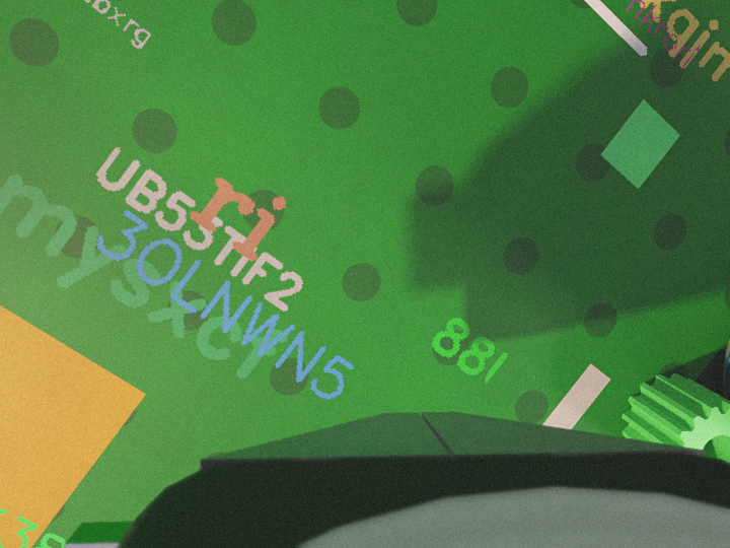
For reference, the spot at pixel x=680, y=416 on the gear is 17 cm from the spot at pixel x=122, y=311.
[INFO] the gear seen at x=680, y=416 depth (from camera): 21 cm
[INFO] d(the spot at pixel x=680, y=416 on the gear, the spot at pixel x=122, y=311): 17 cm
